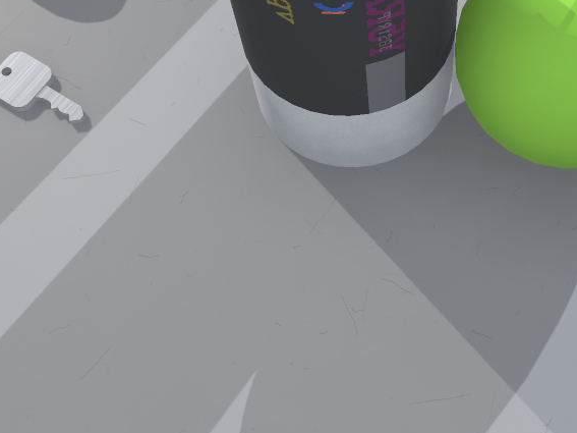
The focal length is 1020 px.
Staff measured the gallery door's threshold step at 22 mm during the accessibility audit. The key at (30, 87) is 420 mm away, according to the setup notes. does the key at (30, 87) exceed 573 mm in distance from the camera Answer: Nope
